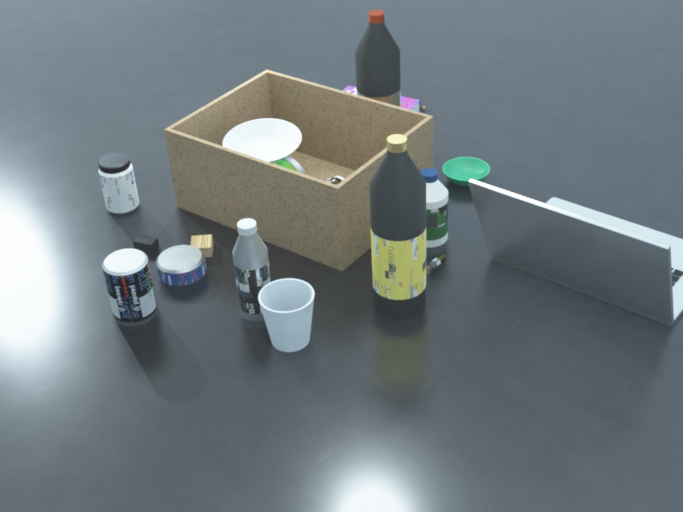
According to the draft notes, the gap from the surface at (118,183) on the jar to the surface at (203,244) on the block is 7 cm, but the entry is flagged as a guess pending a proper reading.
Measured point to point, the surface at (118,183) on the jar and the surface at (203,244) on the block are 23 cm apart.
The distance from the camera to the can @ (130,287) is 162 cm.
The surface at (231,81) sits 242 cm from the camera.
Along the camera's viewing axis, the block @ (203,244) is 182 cm out.
